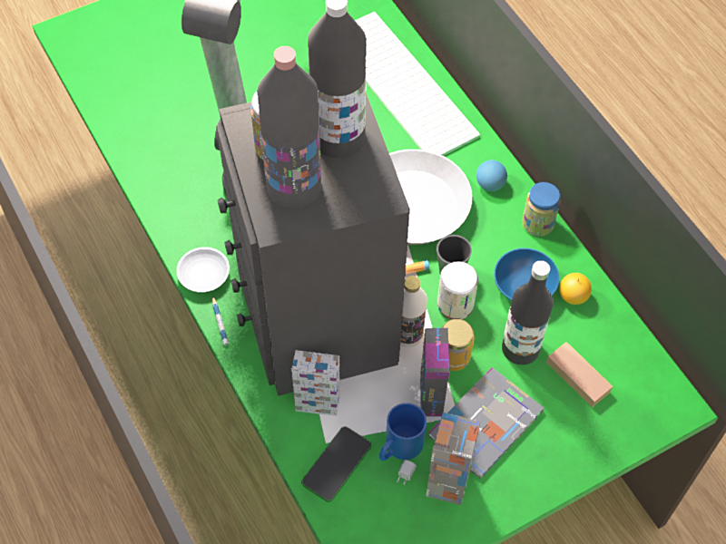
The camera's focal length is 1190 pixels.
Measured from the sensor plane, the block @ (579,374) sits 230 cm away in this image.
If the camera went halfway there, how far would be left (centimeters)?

115 cm

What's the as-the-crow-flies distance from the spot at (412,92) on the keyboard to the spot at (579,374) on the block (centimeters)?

78 cm

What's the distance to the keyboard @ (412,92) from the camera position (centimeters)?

268 cm

